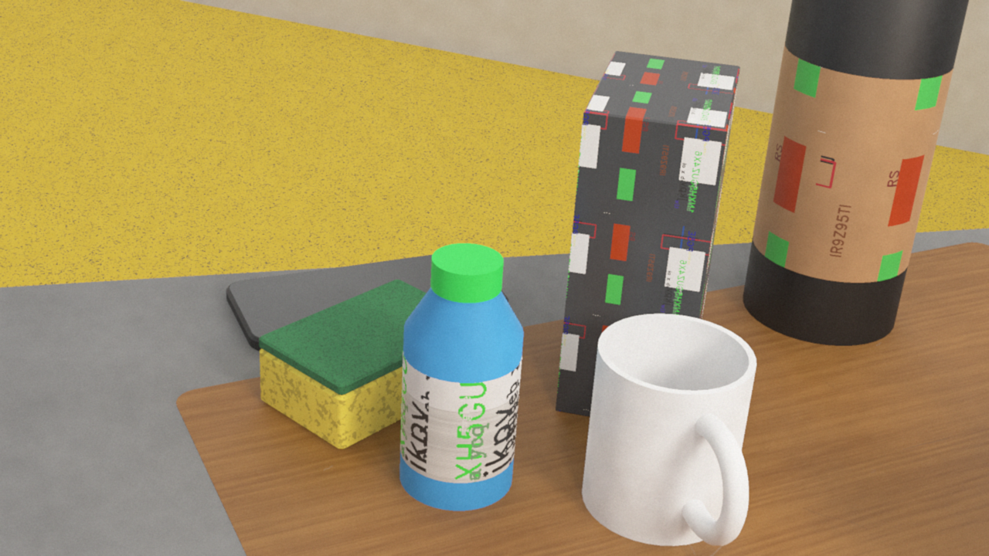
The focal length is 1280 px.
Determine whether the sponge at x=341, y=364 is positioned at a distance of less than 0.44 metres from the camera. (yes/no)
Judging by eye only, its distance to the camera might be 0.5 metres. no
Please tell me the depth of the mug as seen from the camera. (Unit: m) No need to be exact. 0.52 metres
